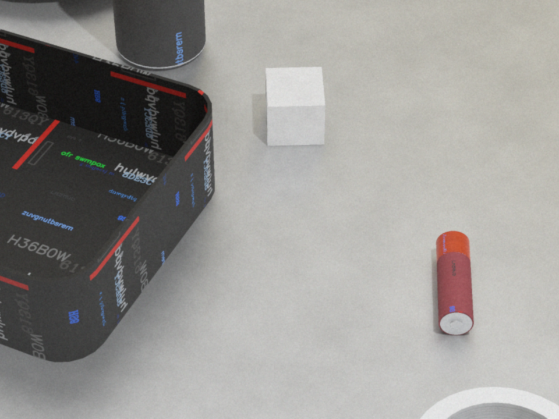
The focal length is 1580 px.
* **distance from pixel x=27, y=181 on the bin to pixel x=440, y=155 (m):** 0.278
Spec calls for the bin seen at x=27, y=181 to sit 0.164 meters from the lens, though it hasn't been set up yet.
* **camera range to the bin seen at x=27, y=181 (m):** 1.048
